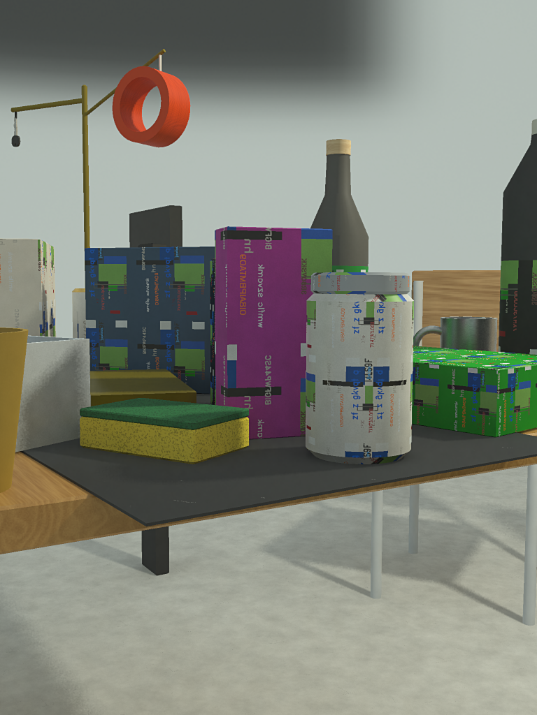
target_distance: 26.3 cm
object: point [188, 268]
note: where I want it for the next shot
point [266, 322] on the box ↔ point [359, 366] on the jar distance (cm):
12
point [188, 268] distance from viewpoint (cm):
90.6
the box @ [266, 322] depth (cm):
64
